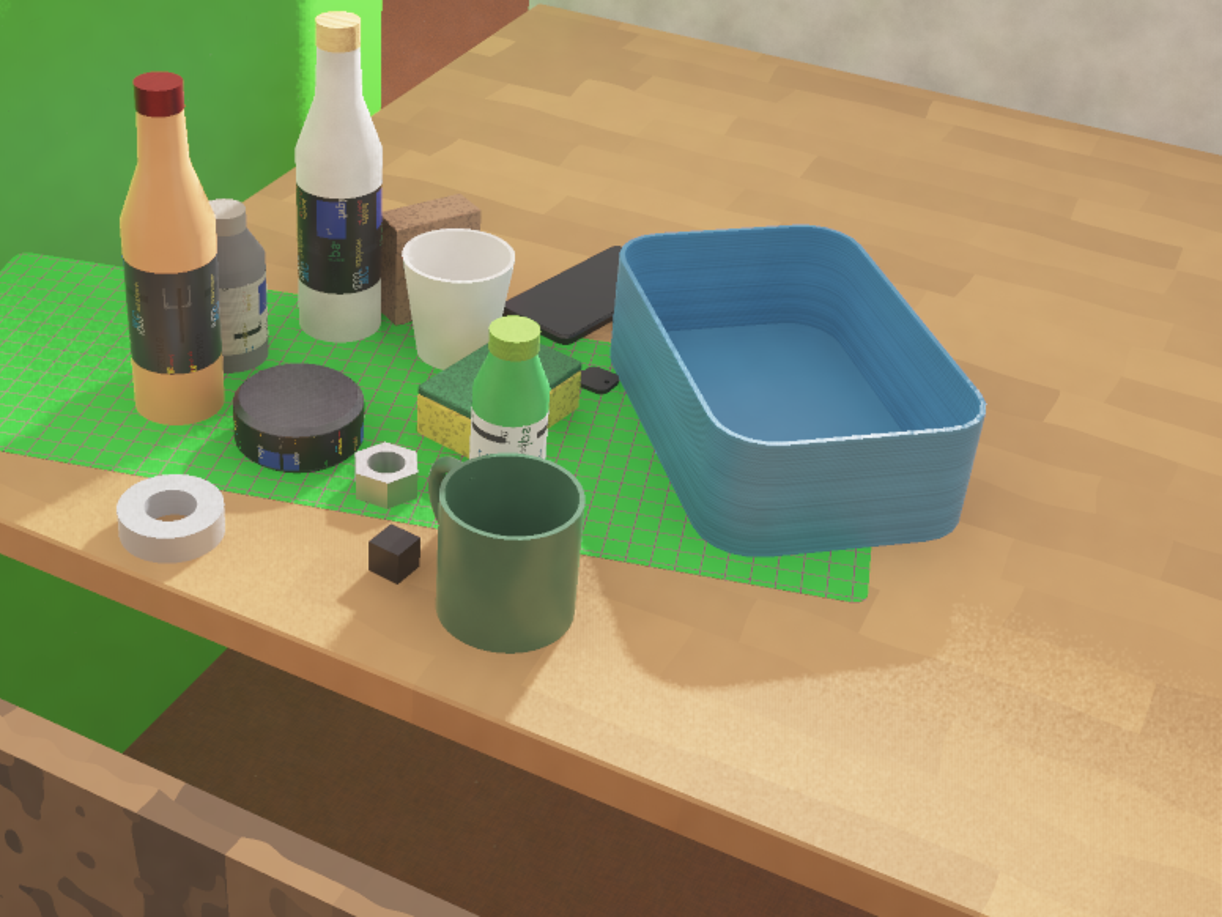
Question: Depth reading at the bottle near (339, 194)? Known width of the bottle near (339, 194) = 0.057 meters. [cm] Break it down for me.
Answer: Actual size = 5.7 cm (given)
Endpoints: (296, 176), (381, 176)
Size in the image = 381 - 296 = 85 px
Focal length ≈ 1710 px
Depth = focal length * actual size / size in the image = 1710 * 5.7 / 85 = 114.7 cm
